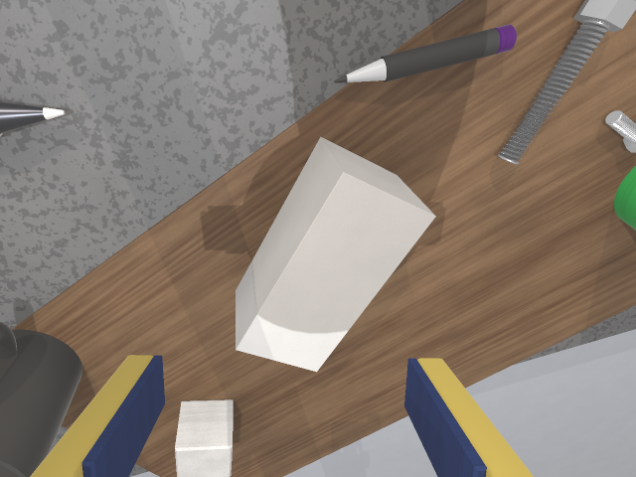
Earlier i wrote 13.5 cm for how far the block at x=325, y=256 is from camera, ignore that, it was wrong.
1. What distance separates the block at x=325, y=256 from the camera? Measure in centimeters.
18.1
